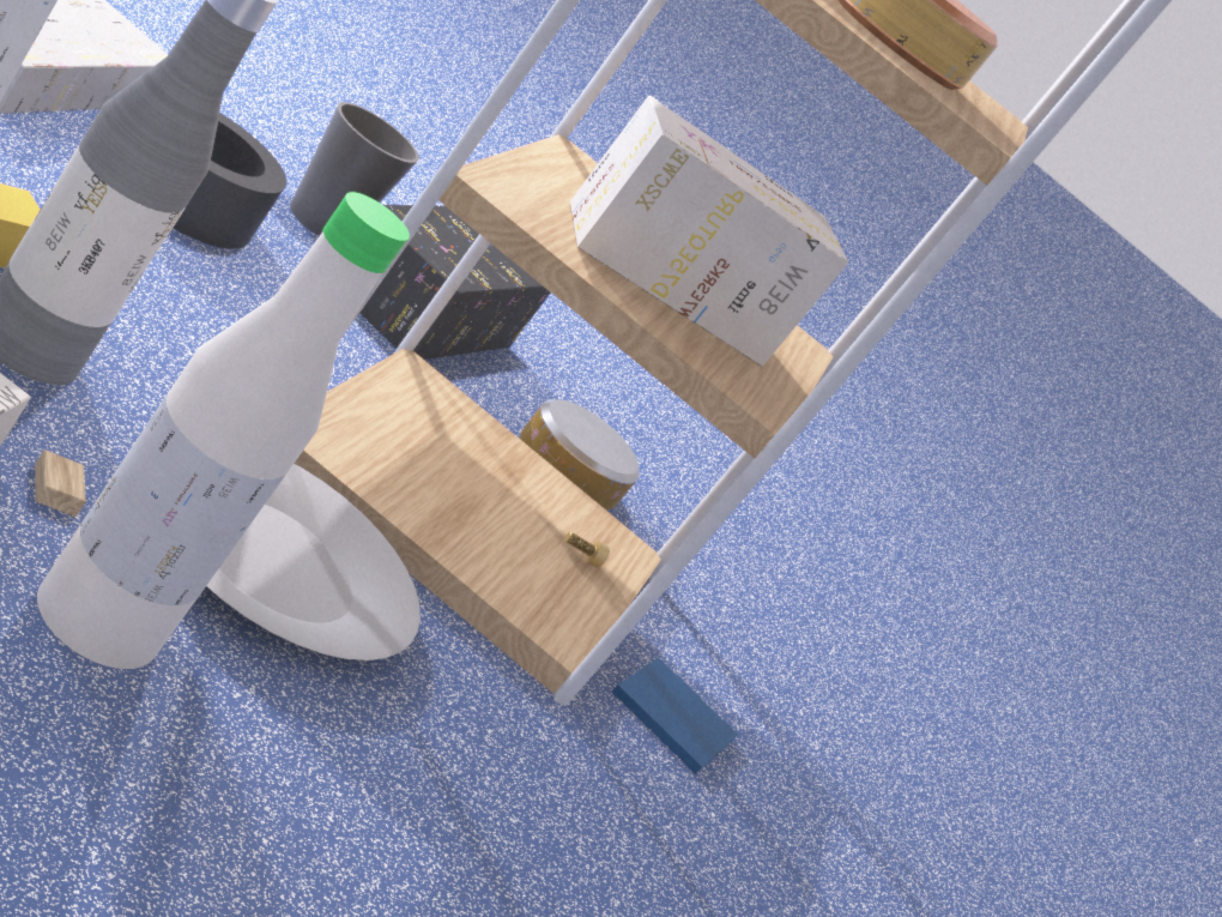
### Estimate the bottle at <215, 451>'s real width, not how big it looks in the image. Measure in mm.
58

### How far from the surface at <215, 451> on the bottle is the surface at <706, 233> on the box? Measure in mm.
350

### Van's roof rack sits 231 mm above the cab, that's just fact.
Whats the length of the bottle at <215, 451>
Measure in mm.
236

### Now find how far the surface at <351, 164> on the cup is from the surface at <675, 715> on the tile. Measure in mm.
482

